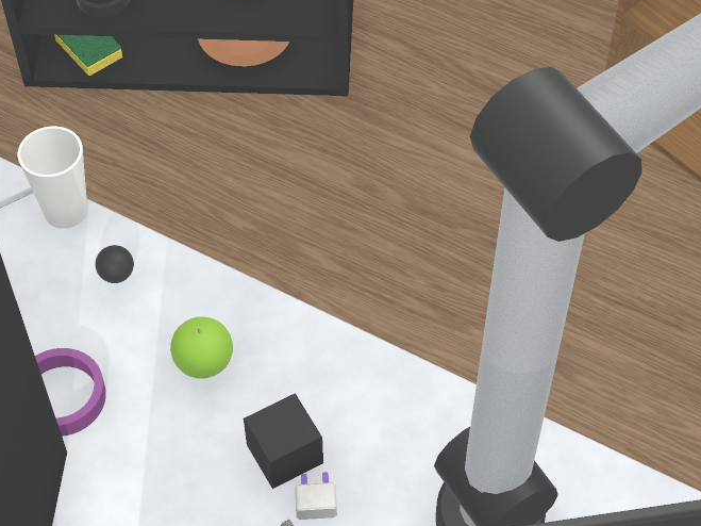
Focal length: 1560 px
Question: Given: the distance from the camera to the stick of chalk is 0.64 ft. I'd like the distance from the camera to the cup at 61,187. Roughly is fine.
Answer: Maybe 6 ft.

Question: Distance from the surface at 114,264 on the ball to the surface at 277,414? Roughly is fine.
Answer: Close to 1 ft.

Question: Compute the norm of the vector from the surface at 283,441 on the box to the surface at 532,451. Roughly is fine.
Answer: Just about 1 ft.

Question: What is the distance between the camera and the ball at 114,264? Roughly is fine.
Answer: Depth: 6 ft.

